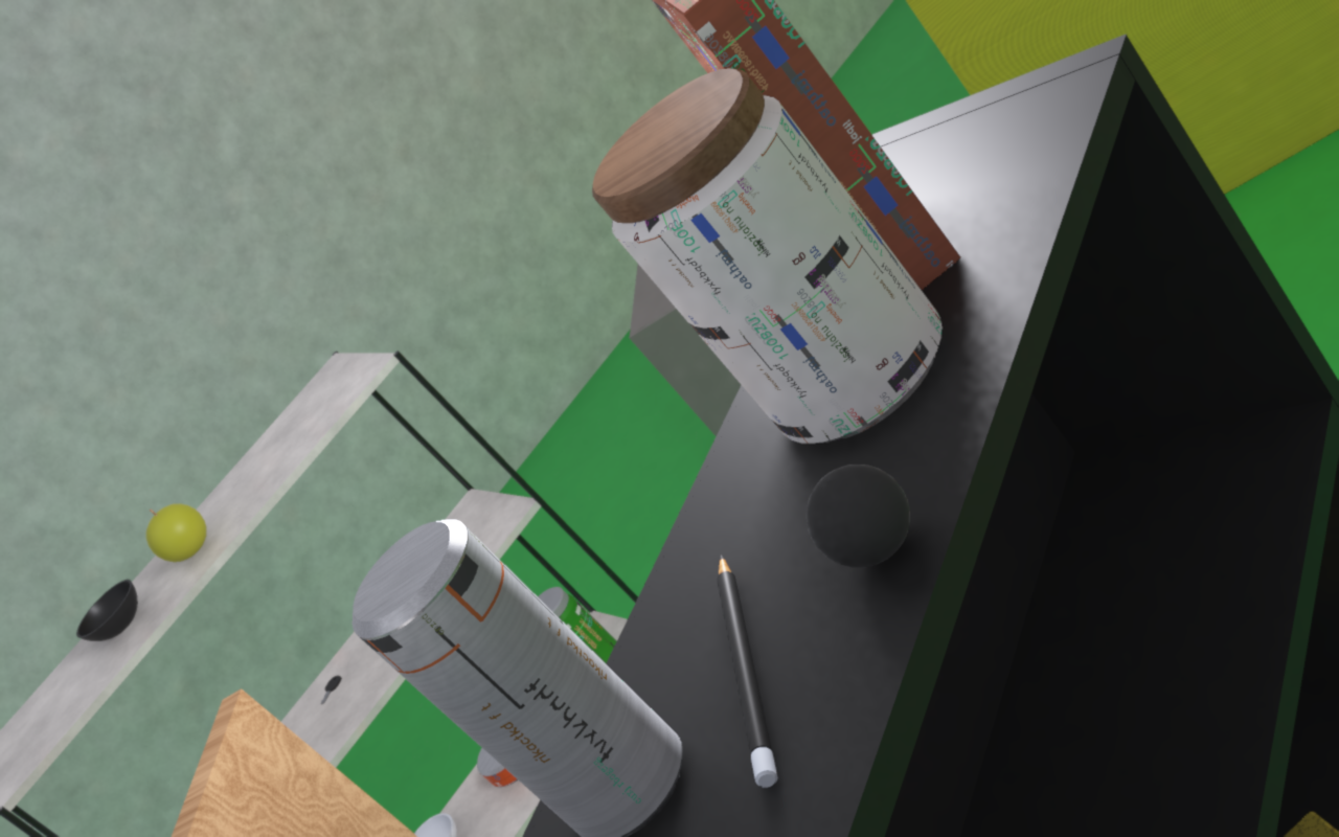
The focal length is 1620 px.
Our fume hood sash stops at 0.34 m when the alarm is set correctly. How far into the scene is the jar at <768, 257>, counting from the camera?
0.65 m
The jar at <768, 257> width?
0.09 m
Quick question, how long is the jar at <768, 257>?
0.17 m
